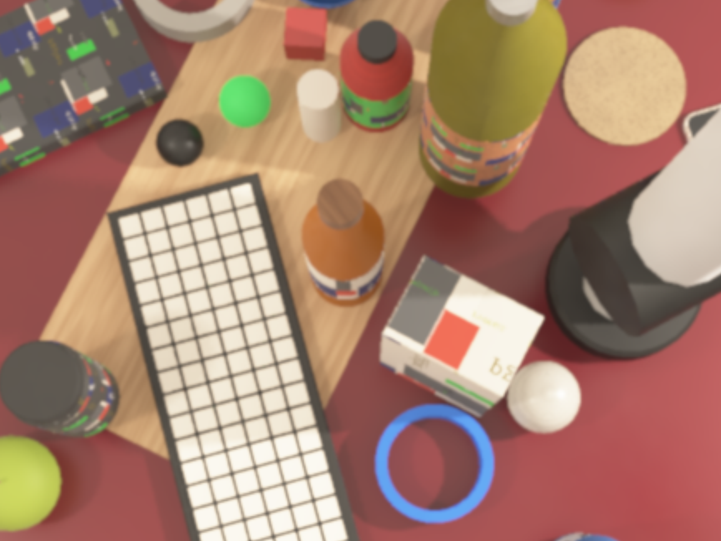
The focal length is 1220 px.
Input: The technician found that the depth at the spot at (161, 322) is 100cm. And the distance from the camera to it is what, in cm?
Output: 100cm
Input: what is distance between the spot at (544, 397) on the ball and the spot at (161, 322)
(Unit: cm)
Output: 31.5cm
